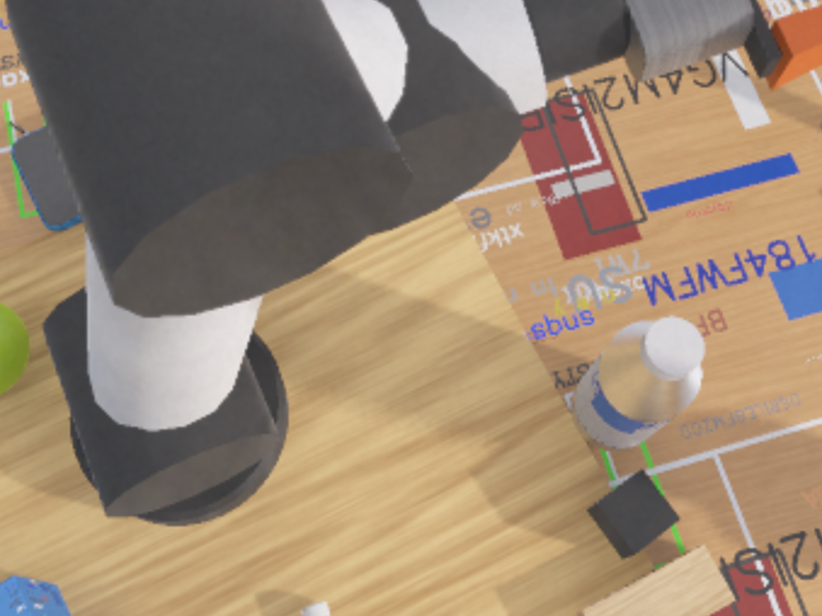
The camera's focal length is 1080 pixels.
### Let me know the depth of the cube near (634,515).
about 63.2 cm

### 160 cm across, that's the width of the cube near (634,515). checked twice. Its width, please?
About 4 cm, going by the photo. Is 160 cm a typo?

